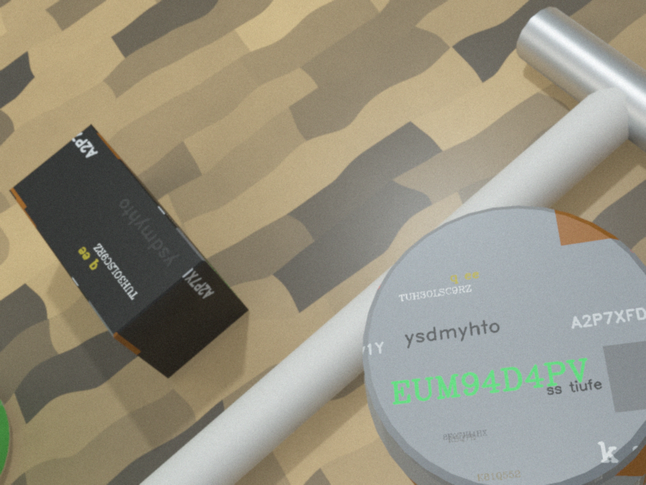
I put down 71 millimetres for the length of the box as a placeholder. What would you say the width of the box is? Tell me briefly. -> It's about 47 millimetres across.
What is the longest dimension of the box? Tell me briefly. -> Probably 109 millimetres.
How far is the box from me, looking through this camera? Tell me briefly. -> I'd estimate 378 millimetres.
